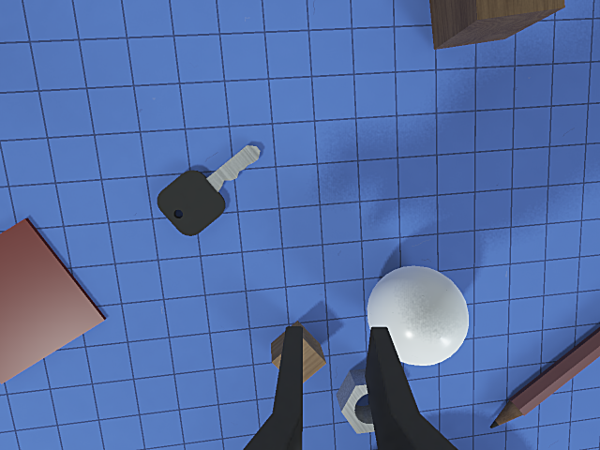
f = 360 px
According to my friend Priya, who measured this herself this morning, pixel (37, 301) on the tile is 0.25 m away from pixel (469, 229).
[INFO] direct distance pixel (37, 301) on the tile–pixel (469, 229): 0.25 m
